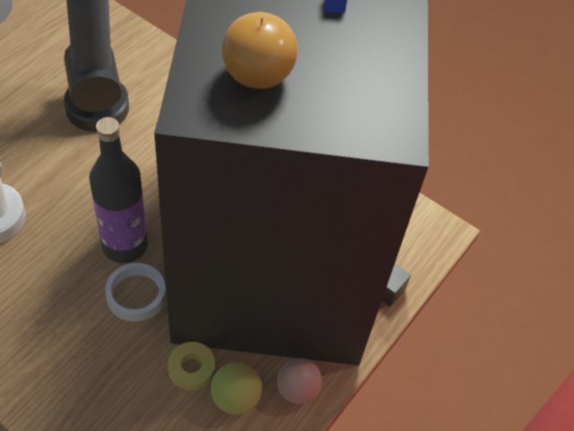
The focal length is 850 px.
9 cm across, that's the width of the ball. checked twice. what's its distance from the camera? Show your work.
Physical span = 9.0 cm, as given
Edge pixels: (277, 381), (321, 381)
Apparent span = 321 - 277 = 44 px
Depth = focal length * physical span / apparent span = 850 * 9.0 / 44 = 173.9 cm
